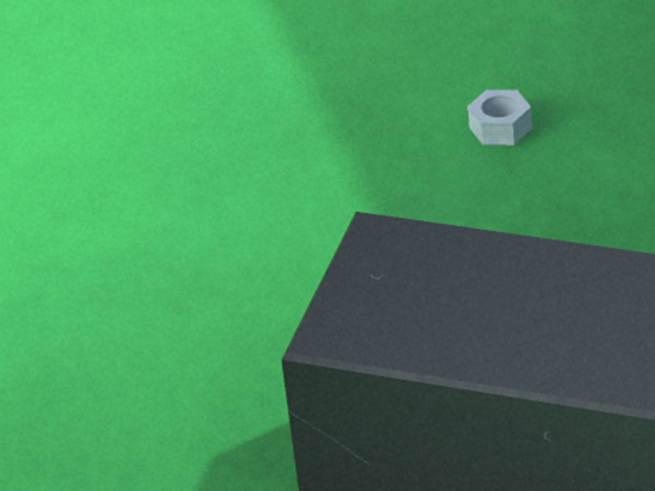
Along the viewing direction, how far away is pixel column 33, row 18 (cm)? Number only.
56.9

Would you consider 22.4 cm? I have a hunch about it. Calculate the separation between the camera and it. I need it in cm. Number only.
56.9

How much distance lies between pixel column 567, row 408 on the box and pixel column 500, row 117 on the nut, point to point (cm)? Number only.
11.2

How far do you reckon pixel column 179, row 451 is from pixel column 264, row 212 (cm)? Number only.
6

